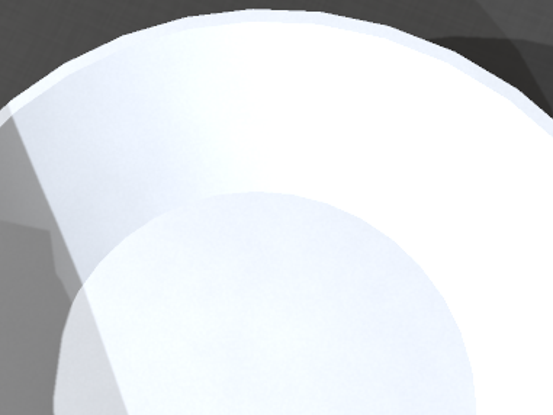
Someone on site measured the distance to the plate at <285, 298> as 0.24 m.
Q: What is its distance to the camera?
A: 0.24 m
